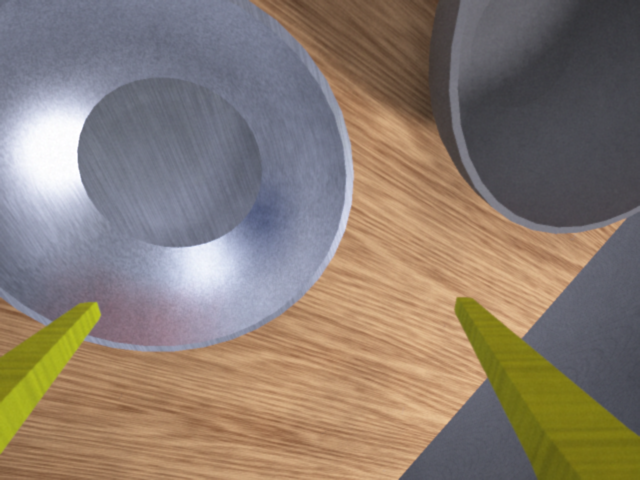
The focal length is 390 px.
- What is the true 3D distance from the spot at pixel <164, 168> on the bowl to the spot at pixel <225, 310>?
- Roughly 6.9 centimeters
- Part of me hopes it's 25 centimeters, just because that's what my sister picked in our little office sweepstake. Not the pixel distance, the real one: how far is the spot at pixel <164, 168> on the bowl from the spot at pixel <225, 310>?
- Roughly 6.9 centimeters
